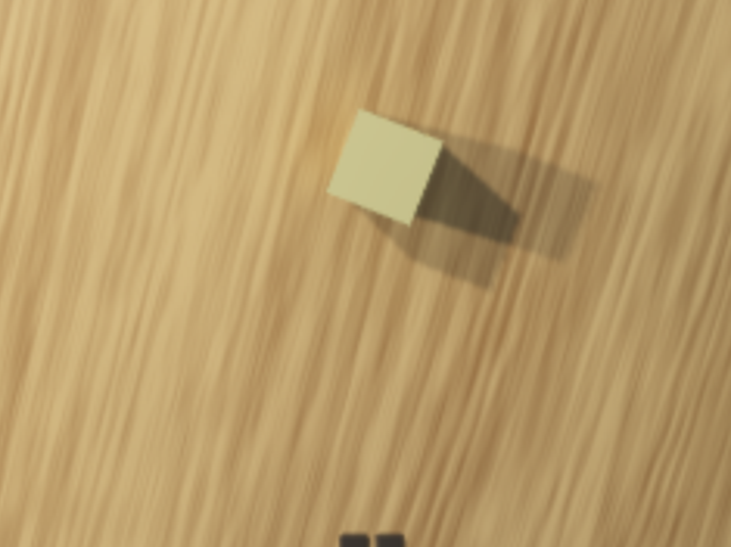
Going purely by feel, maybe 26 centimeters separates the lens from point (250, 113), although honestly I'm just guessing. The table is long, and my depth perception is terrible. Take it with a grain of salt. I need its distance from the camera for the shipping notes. Approximately 23.2 centimeters
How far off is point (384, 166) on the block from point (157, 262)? Approximately 7.8 centimeters
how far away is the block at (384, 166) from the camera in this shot Approximately 21 centimeters
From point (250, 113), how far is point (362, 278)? Approximately 5.9 centimeters
